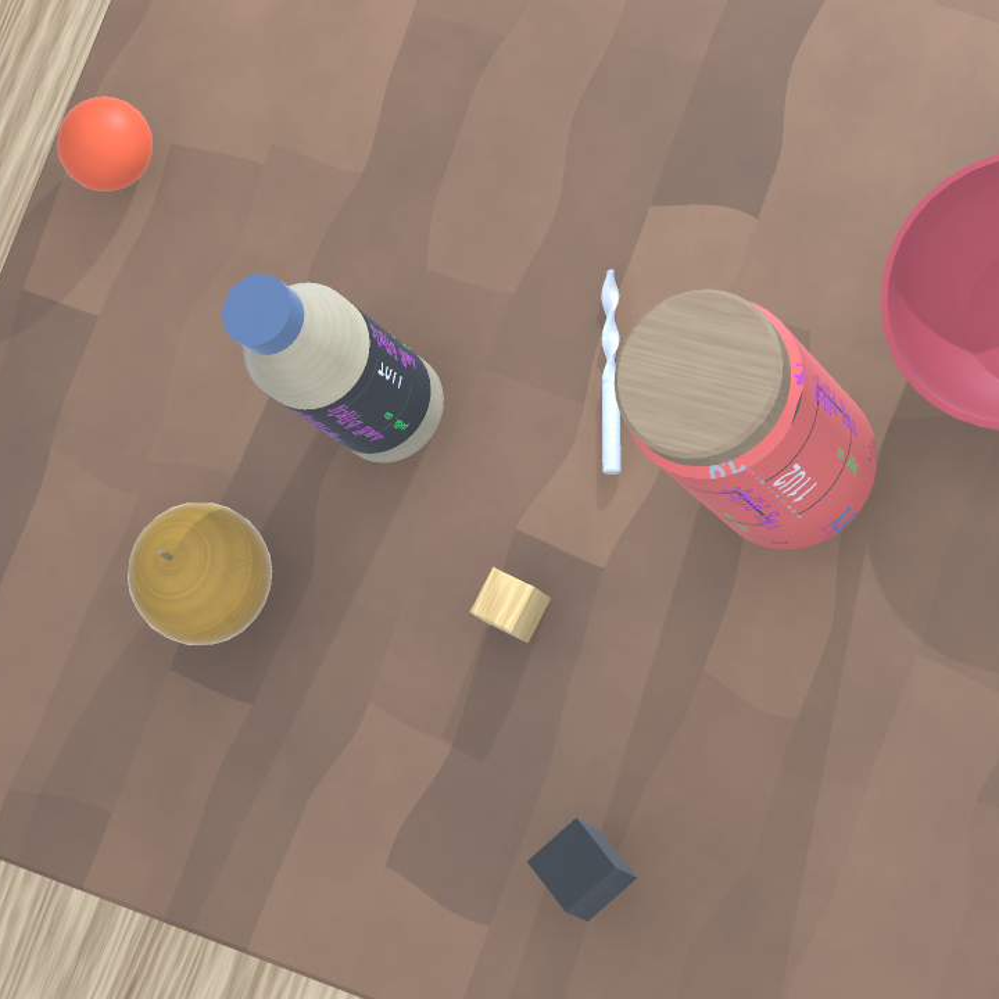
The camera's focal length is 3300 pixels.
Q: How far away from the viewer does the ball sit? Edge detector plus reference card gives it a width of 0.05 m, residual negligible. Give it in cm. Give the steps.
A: Physical size ≈ 5.0 cm (from the question)
Opposite edges: (57, 144), (151, 144)
Size in pixels = 151 - 57 = 94 px
Distance = focal length · physical size / size in pixels = 3300 · 5.0 / 94 = 175.5 cm
